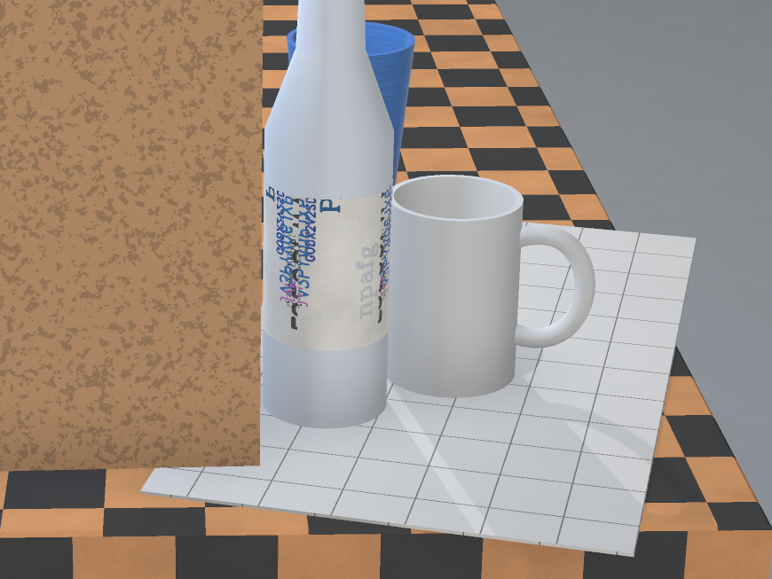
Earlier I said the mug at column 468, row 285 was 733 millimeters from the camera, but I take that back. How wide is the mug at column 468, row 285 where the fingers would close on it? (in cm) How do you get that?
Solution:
Distance from the camera ~ 108.4 cm
Endpoints: (389, 284), (594, 290)
Size in pixels = sqrt((594 - 389)**2 + (290 - 284)**2) = 205 px
Focal length ~ 2240 px
True size = distance from the camera * size in pixels / focal length = 108.4 * 205 / 2240 = 9.9 cm
